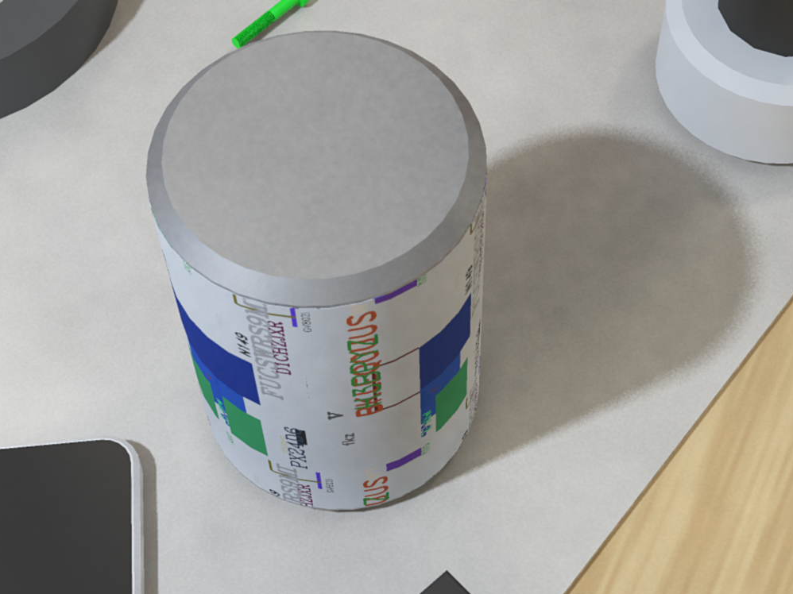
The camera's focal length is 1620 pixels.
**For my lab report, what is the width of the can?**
0.07 metres

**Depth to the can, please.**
0.33 metres

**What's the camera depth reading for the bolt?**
0.5 metres

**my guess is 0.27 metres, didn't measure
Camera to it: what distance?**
0.5 metres

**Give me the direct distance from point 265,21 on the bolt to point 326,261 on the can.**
0.19 metres

